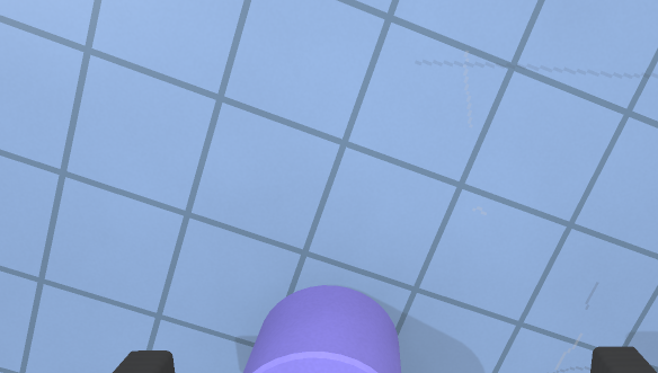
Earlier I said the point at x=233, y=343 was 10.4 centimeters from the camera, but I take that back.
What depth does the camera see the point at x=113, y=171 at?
Looks like 11.7 centimeters.

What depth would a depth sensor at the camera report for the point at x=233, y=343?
Maybe 12.8 centimeters.

